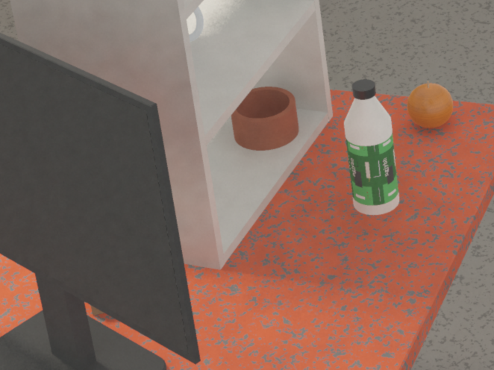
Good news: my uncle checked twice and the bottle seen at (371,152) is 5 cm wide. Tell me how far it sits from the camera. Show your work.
True span ≈ 5.0 cm (your figure)
Edges: (347, 149), (393, 144)
Apparent span = sqrt((393 - 347)^2 + (149 - 144)^2) = 46 px
Focal length ≈ 2080 px
Distance from the camera = focal length * true span / apparent span = 2080 * 5.0 / 46 = 226.1 cm
